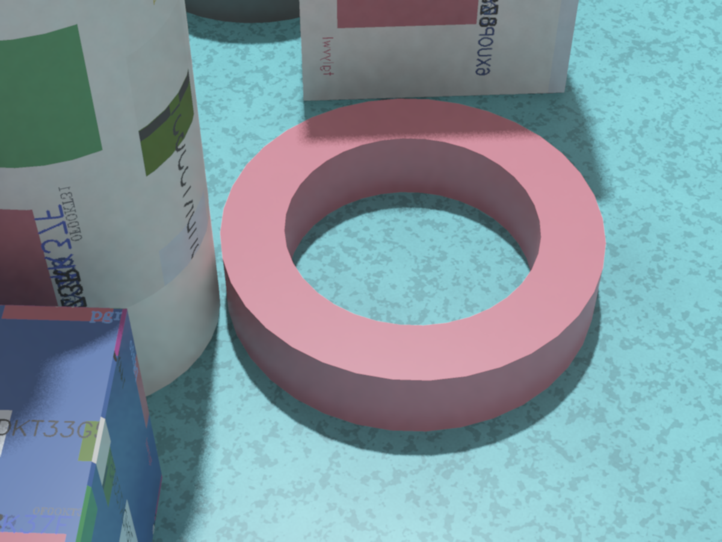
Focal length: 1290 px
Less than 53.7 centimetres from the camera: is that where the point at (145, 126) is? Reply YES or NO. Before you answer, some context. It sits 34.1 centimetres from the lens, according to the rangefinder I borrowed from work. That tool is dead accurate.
YES
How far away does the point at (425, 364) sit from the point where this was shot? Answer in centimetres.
39 centimetres
